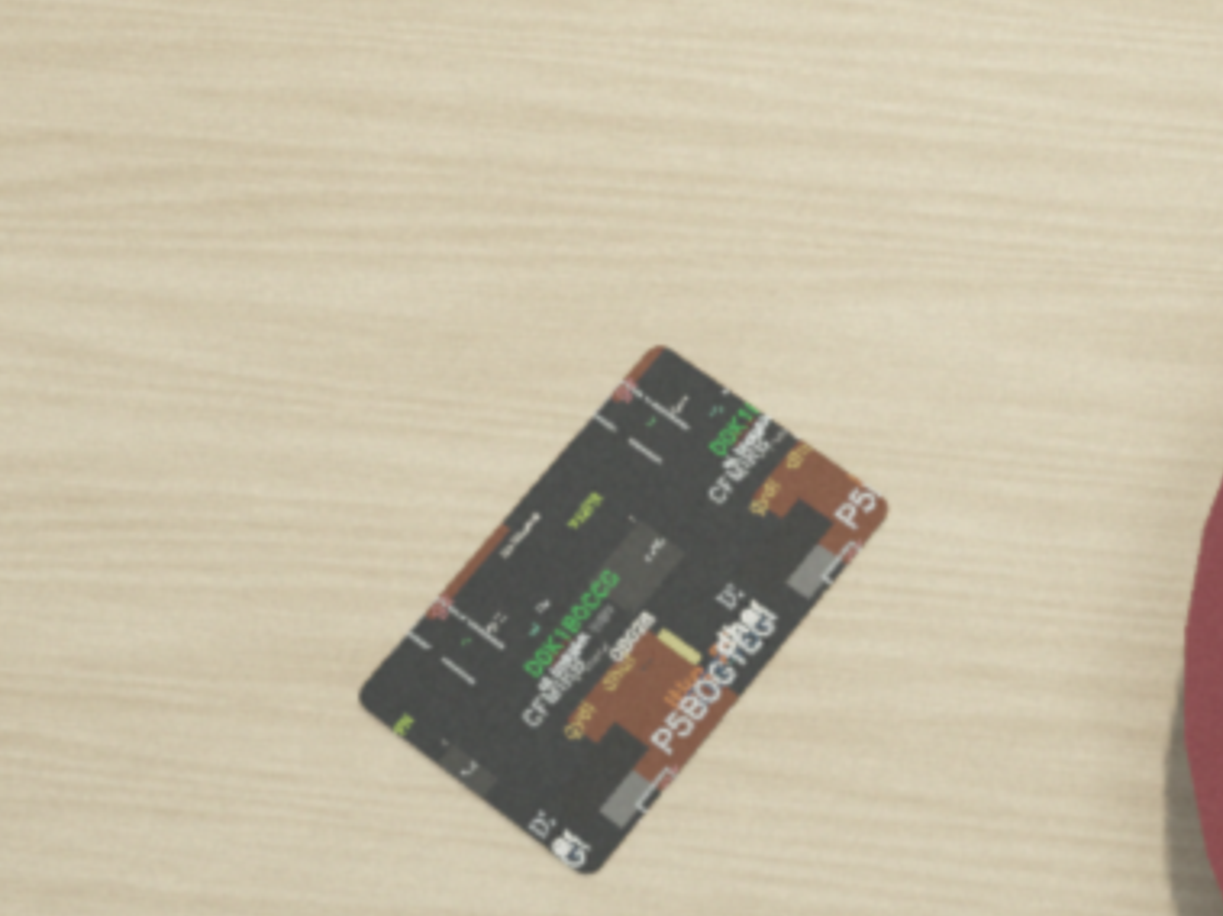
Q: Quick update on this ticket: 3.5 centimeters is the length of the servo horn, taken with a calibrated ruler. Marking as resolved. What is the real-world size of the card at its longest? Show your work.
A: Depth ≈ 49.7 cm
Edge pixels: (472, 788), (771, 420)
Span in pixels = sqrt((771 - 472)^2 + (788 - 420)^2) = 474 px
Focal length ≈ 2830 px
Physical span = depth * span in pixels / focal length = 49.7 * 474 / 2830 = 8.3 cm
